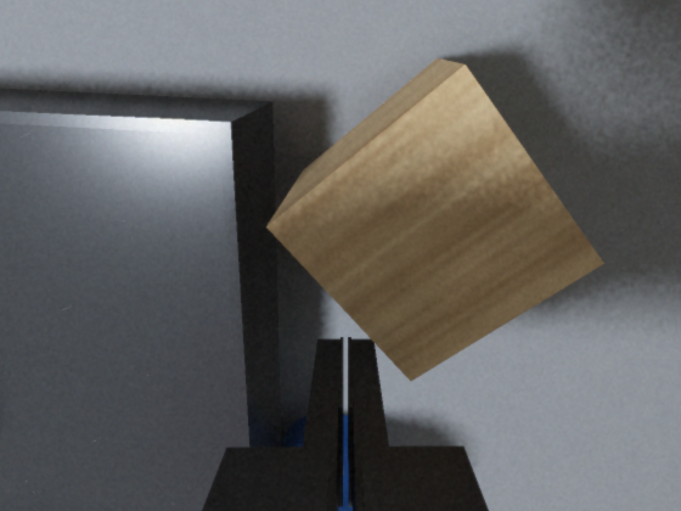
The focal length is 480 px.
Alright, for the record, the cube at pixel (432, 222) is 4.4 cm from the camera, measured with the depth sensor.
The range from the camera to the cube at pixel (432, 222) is 4.4 cm.
